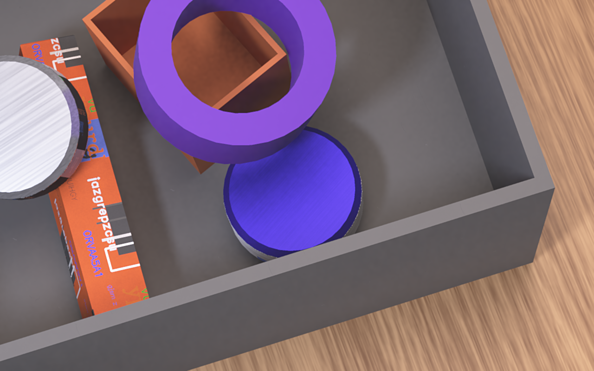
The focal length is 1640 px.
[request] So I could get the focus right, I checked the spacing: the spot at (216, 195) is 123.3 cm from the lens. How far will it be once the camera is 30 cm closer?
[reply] 93.3 cm
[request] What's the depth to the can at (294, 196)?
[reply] 118.5 cm
